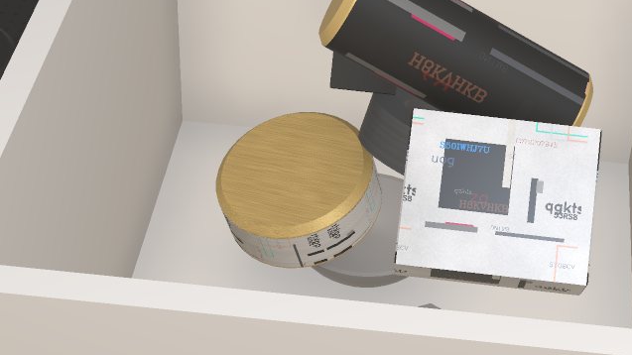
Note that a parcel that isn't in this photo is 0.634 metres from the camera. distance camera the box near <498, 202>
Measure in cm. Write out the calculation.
Real size ≈ 9.1 cm
Opposite edges: (402, 191), (593, 212)
Apparent size = sqrt((593 - 402)^2 + (212 - 191)^2) = 192 px
Focal length ≈ 1600 px
Depth = focal length * real size / apparent size = 1600 * 9.1 / 192 = 75.8 cm
